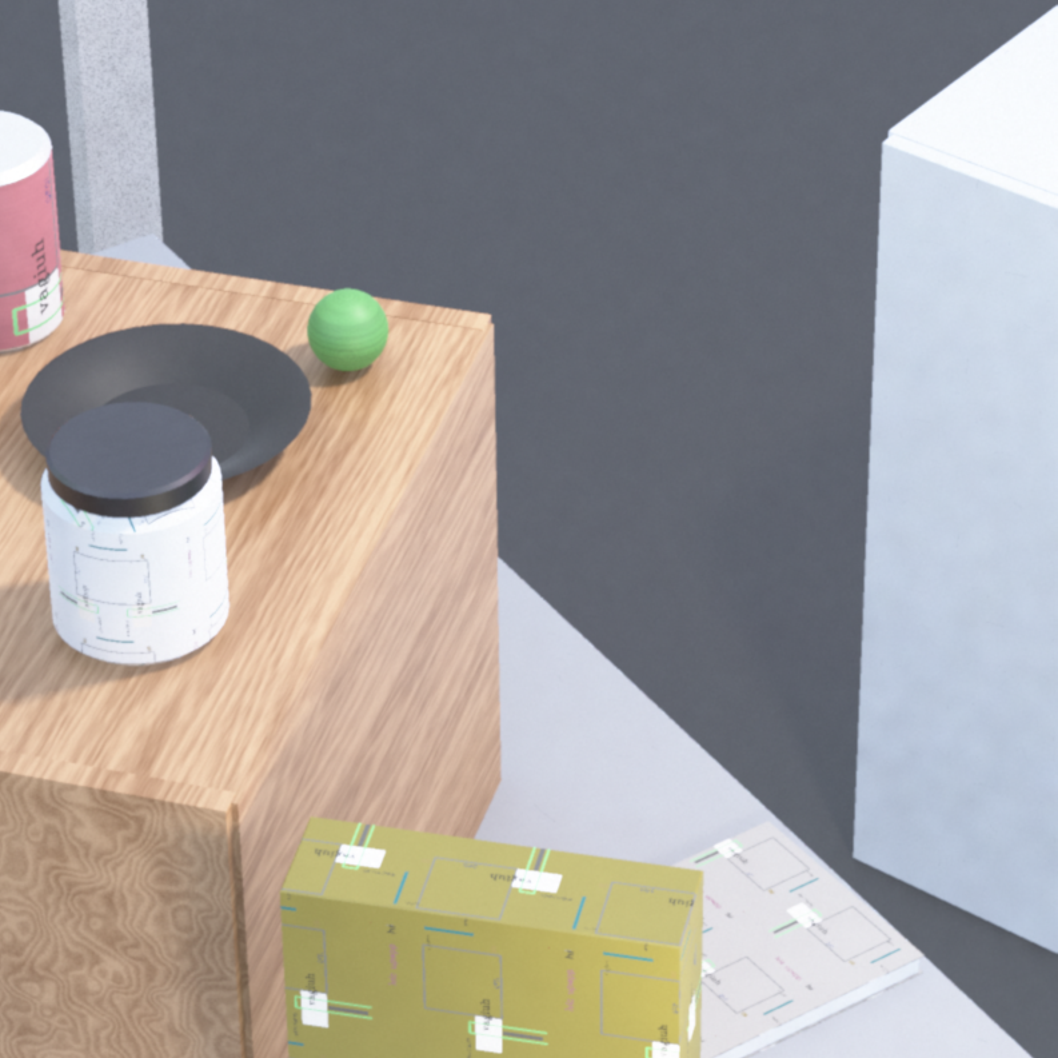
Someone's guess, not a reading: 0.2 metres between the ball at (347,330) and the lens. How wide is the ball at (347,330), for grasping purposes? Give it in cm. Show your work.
Depth ≈ 247.7 cm
Edge pixels: (307, 330), (387, 330)
Span in pixels = 387 - 307 = 80 px
Focal length ≈ 4760 px
Real span = depth × span in pixels / focal length = 247.7 × 80 / 4760 = 4.2 cm
